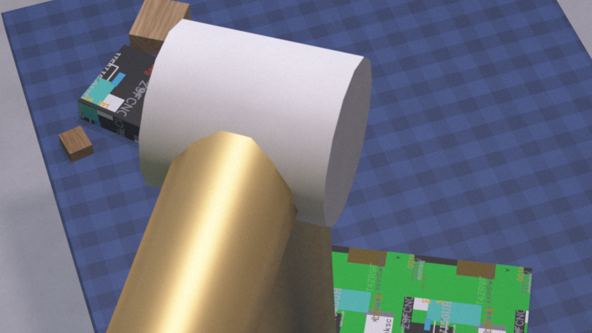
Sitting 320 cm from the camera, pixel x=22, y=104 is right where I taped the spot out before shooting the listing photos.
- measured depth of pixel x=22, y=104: 320 cm.
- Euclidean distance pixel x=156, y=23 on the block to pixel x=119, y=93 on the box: 13.2 cm.
